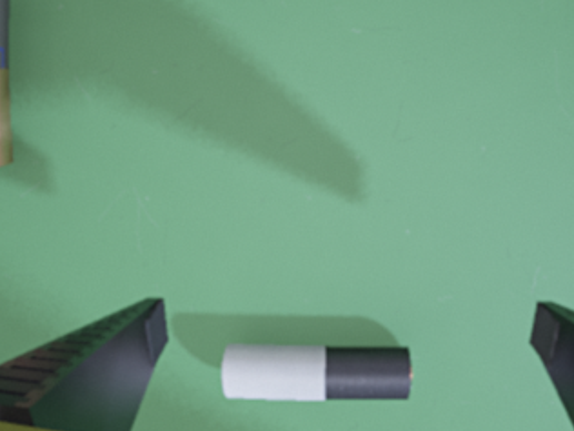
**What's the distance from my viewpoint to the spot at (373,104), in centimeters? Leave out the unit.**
17.4

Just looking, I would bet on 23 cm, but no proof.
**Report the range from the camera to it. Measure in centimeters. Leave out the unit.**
17.4

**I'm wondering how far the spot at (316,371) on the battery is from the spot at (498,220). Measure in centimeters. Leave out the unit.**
8.7

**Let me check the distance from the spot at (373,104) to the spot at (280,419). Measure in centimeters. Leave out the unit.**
13.4

